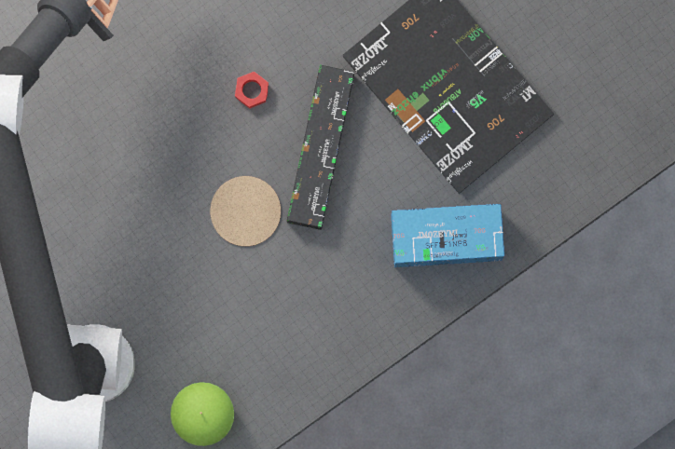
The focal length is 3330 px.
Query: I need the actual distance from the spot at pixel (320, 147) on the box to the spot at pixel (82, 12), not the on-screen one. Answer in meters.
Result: Just about 0.38 meters.
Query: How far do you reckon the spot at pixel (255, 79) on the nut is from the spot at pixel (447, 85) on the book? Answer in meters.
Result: About 0.24 meters apart.
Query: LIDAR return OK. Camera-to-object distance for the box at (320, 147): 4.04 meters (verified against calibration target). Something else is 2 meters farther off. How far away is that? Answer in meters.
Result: Going by the figure you gave, it's 6.04 meters.
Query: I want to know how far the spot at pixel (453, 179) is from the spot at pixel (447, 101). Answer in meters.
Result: 0.1 meters
